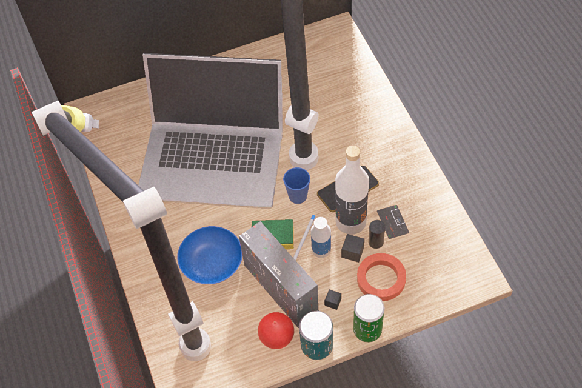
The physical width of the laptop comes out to 0.35 metres.
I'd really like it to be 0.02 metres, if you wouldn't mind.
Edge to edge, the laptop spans 0.35 metres.
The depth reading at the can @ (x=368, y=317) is 1.9 metres.
